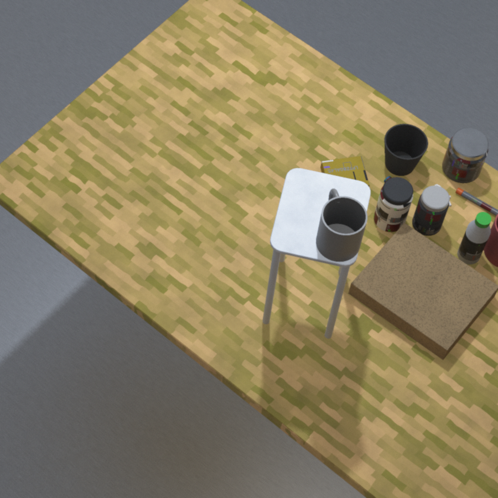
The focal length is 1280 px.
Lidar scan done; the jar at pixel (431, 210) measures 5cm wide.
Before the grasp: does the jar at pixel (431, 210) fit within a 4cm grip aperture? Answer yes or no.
No
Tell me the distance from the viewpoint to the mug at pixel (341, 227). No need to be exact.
194cm
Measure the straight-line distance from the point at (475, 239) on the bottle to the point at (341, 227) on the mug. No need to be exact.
32cm
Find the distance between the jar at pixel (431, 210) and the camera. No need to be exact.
217cm
